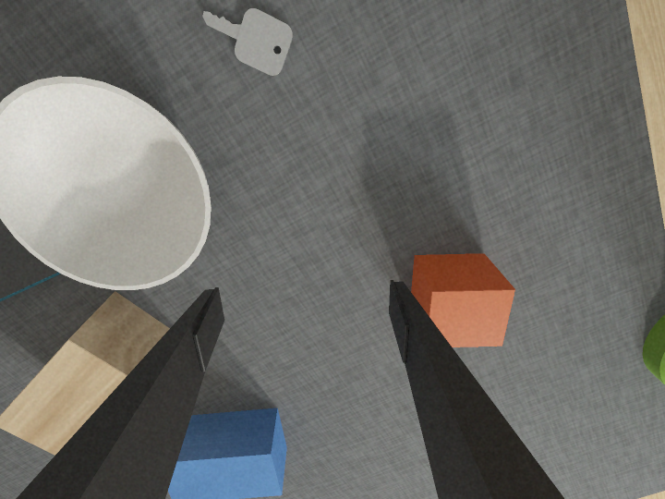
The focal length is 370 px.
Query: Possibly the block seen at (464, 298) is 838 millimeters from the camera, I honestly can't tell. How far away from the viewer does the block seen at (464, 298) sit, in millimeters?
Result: 213 millimeters.
